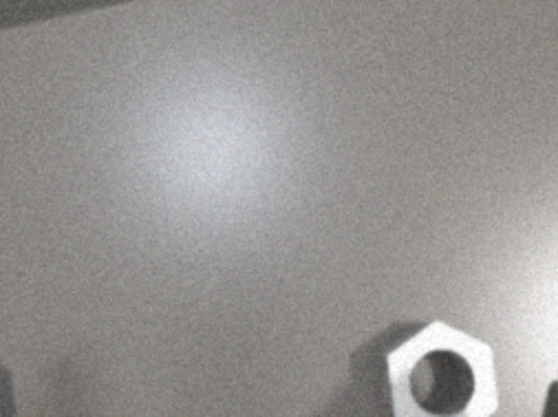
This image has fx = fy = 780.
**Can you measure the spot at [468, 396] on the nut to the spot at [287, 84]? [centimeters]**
Approx. 7.2 cm

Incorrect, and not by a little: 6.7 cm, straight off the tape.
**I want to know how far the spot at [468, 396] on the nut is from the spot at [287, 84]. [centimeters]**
6.7 cm

